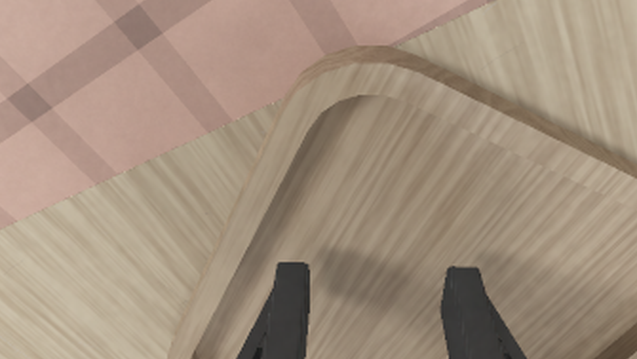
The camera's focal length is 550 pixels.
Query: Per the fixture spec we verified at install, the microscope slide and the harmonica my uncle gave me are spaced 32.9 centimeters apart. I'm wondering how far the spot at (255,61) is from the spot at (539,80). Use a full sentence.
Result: The direct distance between the spot at (539,80) and the spot at (255,61) works out to 6.7 centimeters.
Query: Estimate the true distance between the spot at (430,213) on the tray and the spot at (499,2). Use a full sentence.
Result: From the spot at (430,213) on the tray to the spot at (499,2) it is 5.7 centimeters.
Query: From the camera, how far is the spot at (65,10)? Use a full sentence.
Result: In camera coordinates, the spot at (65,10) has a depth of 12.7 centimeters.
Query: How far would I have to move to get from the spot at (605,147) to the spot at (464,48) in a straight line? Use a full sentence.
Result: Going straight from the spot at (605,147) to the spot at (464,48) covers 4.7 centimeters.
